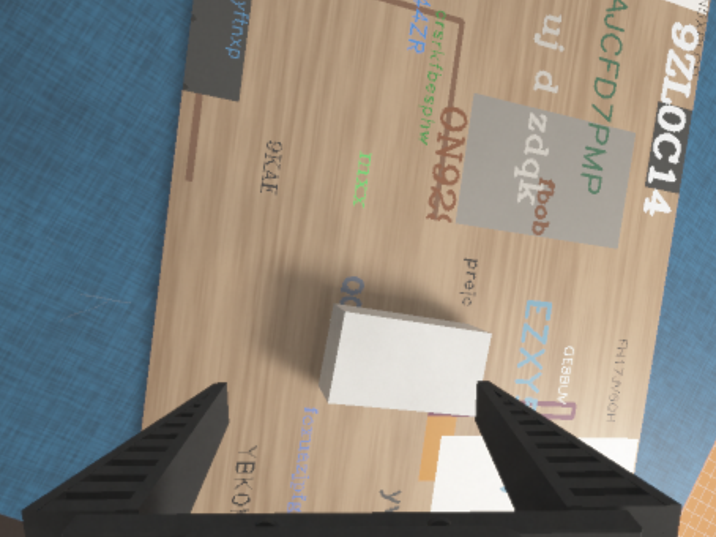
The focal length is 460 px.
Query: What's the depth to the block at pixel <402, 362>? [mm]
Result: Roughly 240 mm.
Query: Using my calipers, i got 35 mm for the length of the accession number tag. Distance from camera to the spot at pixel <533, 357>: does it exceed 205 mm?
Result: yes
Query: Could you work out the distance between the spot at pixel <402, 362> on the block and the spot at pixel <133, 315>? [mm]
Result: roughly 138 mm
